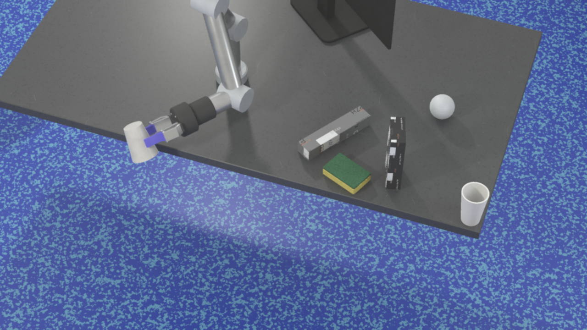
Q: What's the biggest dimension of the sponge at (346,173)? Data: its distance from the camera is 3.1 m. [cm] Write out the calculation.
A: Distance from the camera ≈ 310.0 cm (your figure)
Edge pixels: (329, 161), (364, 185)
Apparent span = √((364 − 329)² + (185 − 161)²) = 42 px
Focal length ≈ 1210 px
Actual span = distance from the camera × apparent span / focal length = 310.0 × 42 / 1210 = 10.8 cm
